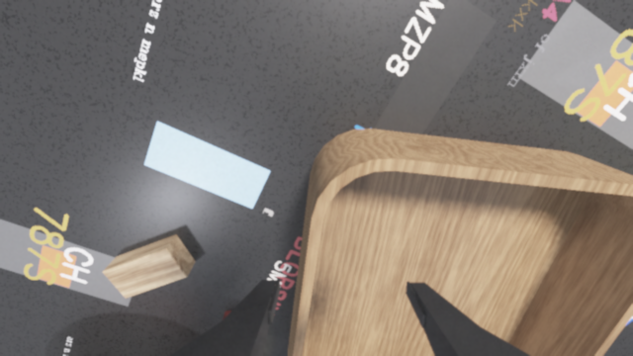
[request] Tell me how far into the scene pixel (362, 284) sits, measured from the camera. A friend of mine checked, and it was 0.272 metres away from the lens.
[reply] 0.272 metres
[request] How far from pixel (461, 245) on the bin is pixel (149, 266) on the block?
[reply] Around 0.262 metres
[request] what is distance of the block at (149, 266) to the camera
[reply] Around 0.235 metres
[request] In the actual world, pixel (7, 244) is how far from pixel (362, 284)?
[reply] Around 0.306 metres
